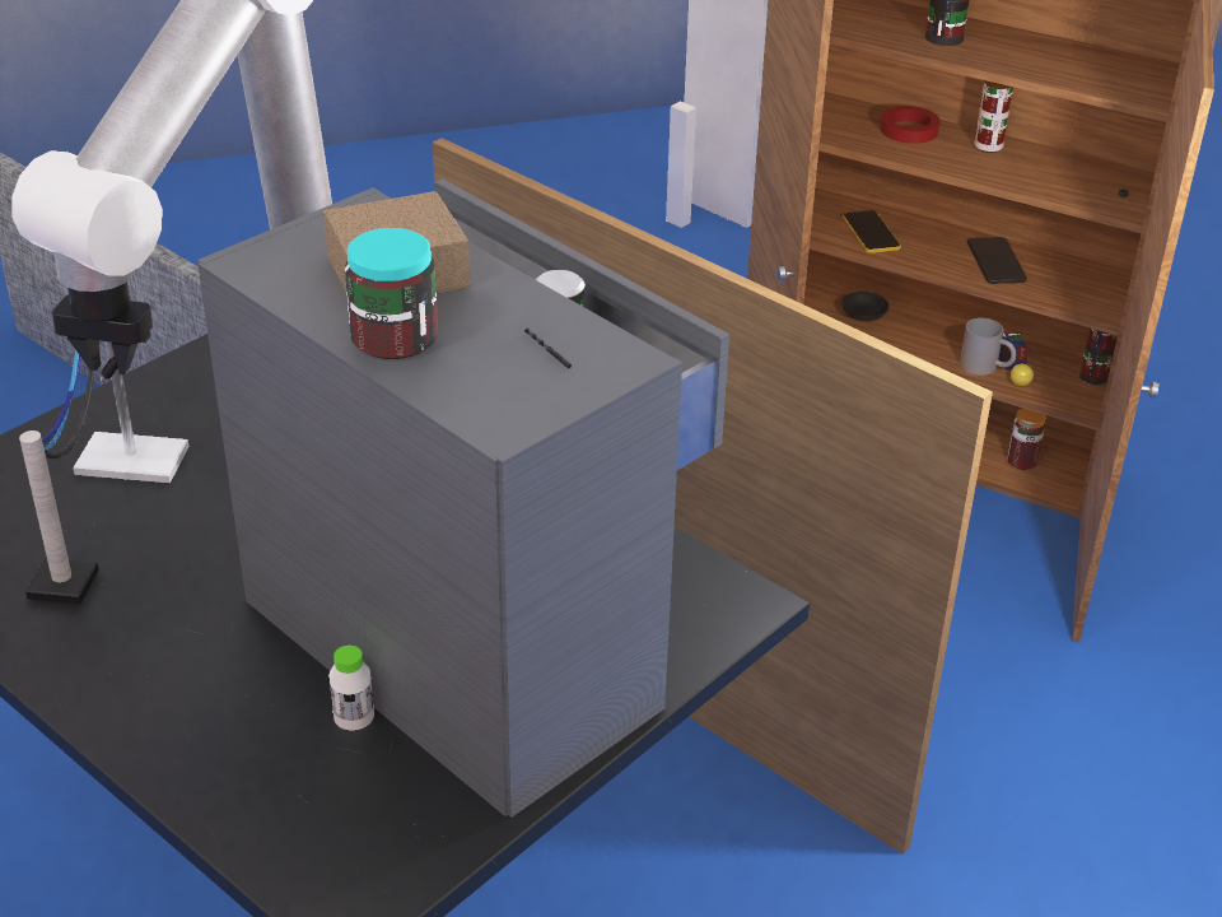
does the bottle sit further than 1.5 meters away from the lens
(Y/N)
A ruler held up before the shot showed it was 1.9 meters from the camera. Y
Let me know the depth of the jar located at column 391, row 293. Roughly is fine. 1.6 meters
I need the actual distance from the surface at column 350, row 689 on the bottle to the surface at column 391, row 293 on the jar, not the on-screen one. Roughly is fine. 0.5 meters
